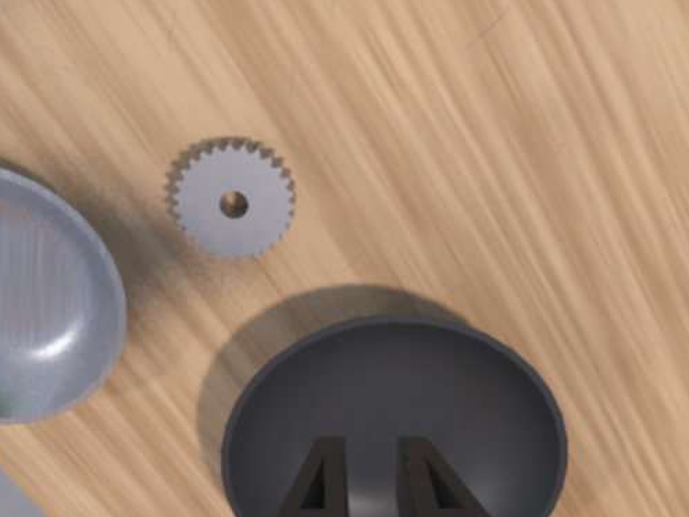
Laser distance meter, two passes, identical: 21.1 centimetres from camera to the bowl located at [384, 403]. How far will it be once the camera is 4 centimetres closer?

17.1 centimetres

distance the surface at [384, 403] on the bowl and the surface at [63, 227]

10.6 centimetres

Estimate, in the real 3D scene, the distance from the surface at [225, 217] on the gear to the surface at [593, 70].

10.2 centimetres

